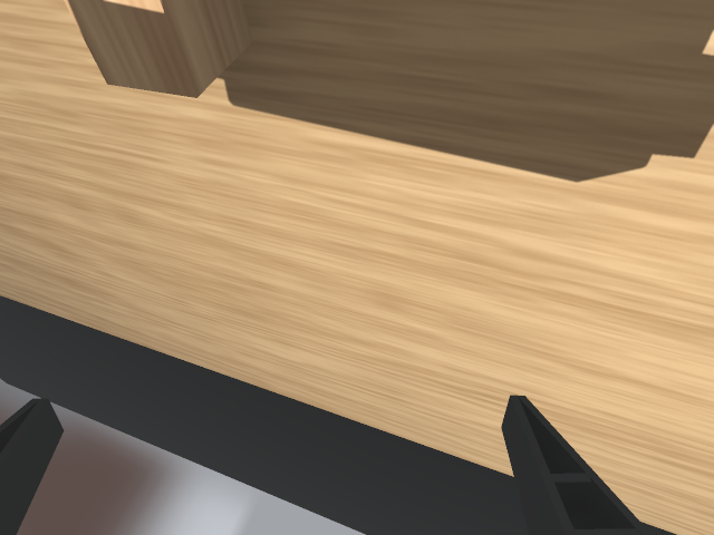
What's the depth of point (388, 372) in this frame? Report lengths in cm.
36.7 cm

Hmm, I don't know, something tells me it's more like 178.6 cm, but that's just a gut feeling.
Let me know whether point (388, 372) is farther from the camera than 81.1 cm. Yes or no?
No

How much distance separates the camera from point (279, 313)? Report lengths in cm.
36.2 cm

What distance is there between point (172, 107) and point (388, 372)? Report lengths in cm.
22.4 cm

